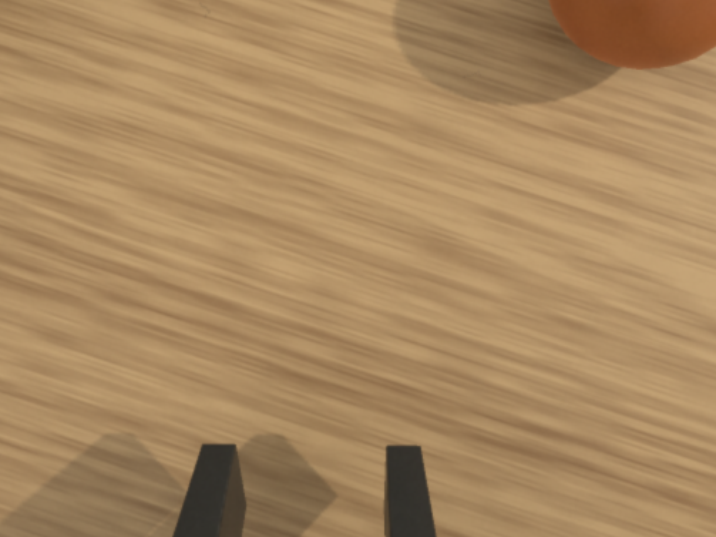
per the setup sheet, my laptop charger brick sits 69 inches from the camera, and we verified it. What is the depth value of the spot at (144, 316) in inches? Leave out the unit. 6.4
